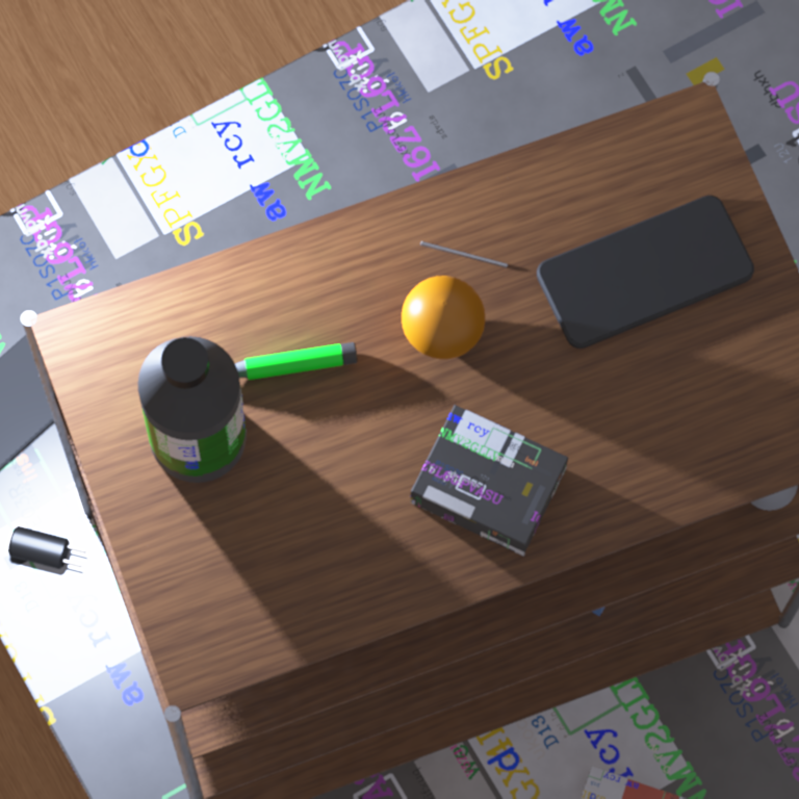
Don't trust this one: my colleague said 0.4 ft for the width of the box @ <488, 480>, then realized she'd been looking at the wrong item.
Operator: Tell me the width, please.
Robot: It measures about 0.3 ft.
